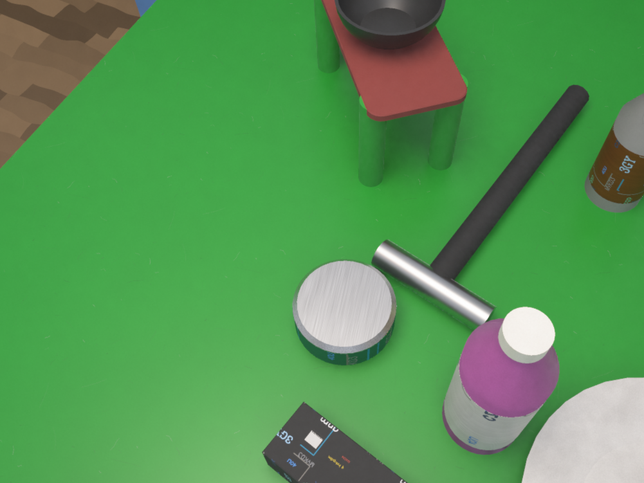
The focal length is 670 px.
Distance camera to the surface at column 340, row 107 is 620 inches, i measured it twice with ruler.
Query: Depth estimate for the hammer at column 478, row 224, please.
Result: 23.2 inches
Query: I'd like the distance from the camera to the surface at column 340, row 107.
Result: Roughly 27.5 inches. The 620 inches figure must have the wrong number or unit.
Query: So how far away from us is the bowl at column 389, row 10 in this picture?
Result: 23.9 inches
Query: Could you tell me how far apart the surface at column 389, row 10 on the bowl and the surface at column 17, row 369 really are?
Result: 17.5 inches
